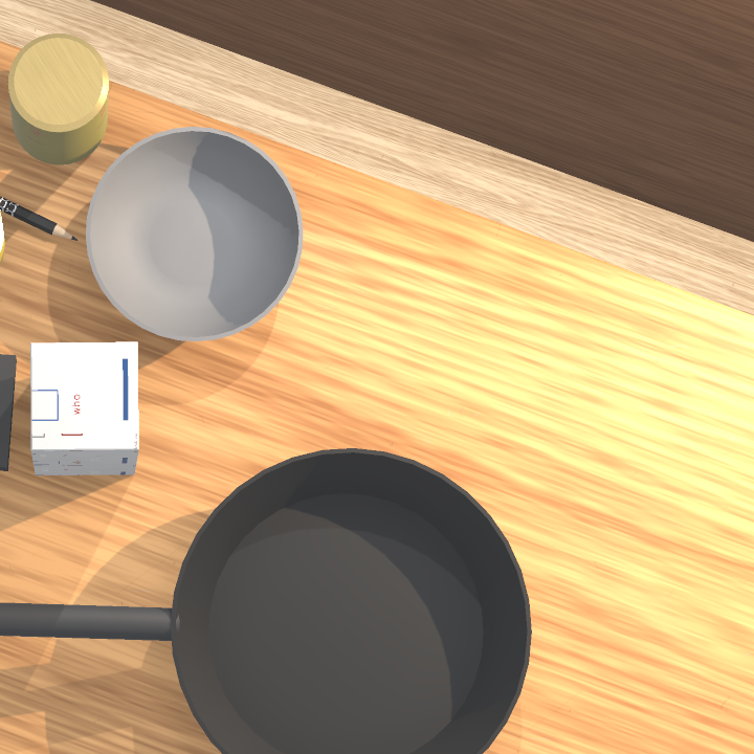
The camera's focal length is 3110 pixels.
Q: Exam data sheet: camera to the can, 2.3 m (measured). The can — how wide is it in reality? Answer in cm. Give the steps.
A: Depth ~ 230.0 cm, as given
Endpoints: (9, 99), (107, 99)
Apparent size = 107 - 9 = 98 px
Real size = depth * apparent size / focal length = 230.0 * 98 / 3110 = 7.2 cm
